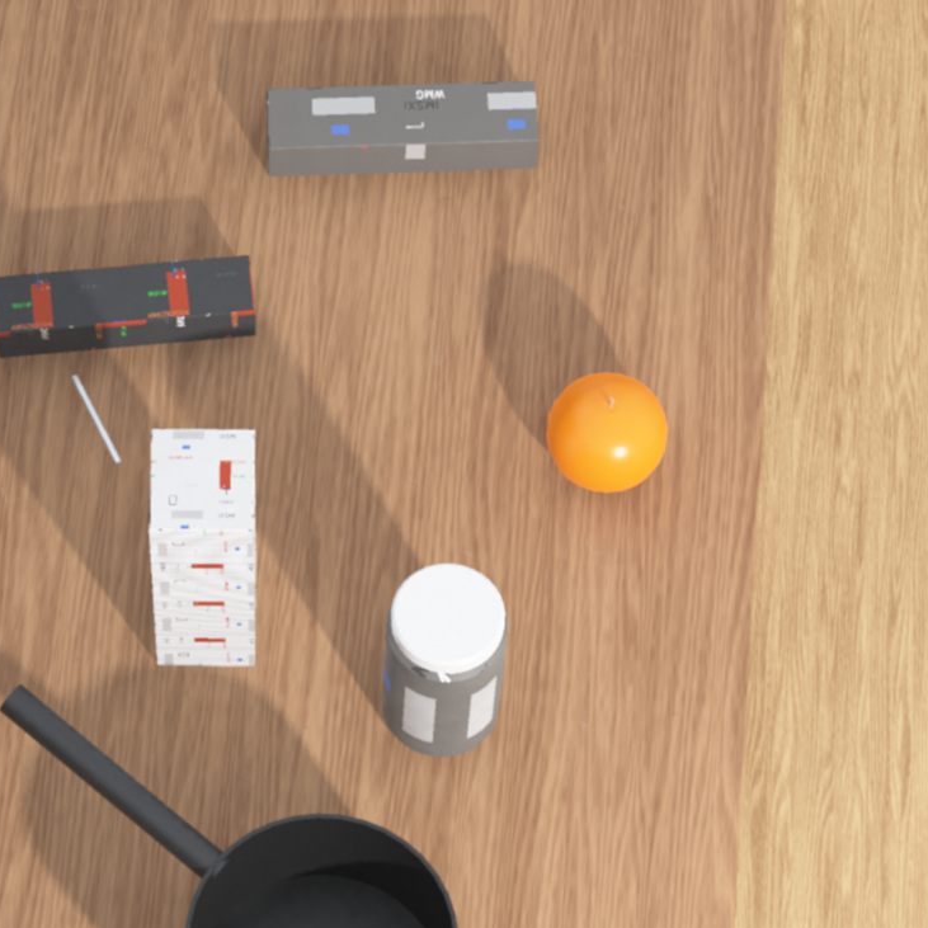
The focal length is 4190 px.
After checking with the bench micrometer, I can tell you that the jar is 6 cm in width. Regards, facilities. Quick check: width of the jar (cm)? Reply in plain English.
Using the given value, 6 cm.
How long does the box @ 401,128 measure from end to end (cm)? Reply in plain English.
It's 15 cm long.
